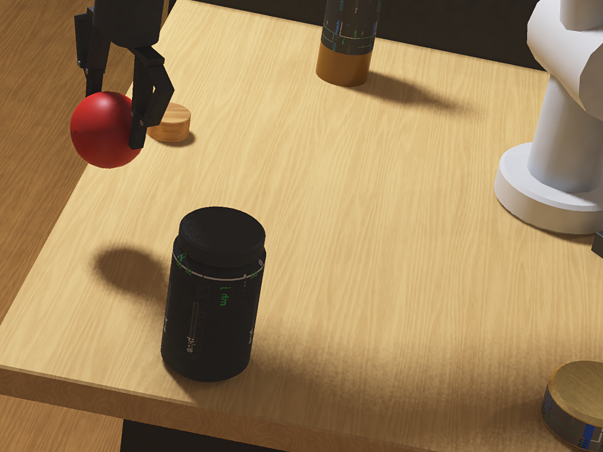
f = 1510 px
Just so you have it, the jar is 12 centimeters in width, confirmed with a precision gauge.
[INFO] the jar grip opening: 12 centimeters.
